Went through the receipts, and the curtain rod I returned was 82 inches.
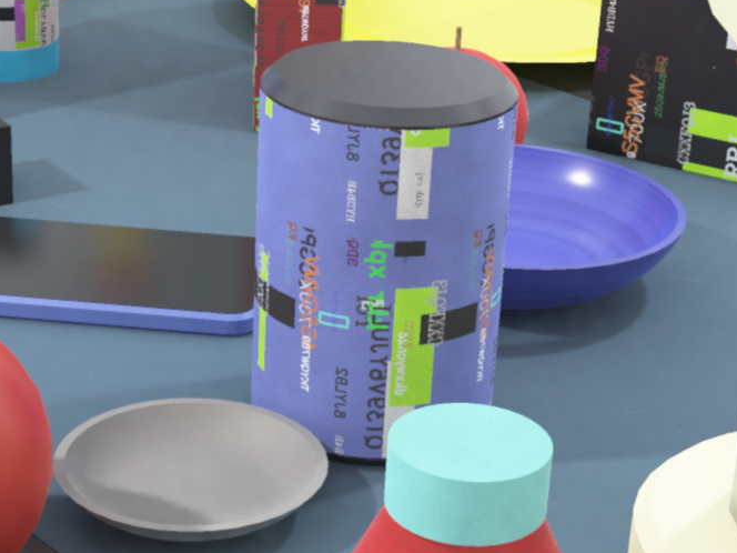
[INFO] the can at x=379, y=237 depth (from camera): 20 inches.
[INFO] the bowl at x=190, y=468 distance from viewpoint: 20 inches.
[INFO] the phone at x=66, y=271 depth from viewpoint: 25 inches.
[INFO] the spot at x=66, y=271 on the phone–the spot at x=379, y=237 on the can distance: 7 inches.
